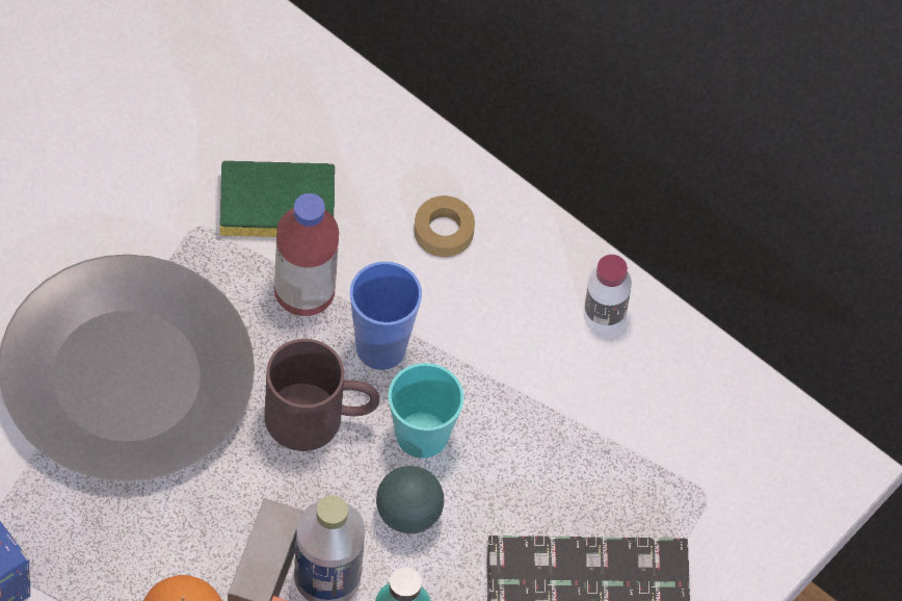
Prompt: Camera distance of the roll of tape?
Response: 18 ft

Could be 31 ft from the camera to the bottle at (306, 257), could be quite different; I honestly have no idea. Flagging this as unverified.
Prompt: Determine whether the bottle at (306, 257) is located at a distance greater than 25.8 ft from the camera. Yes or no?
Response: no

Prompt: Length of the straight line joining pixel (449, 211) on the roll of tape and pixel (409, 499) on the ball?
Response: 1.2 ft

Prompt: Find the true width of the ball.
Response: 0.2 ft

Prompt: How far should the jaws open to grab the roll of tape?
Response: 0.2 ft

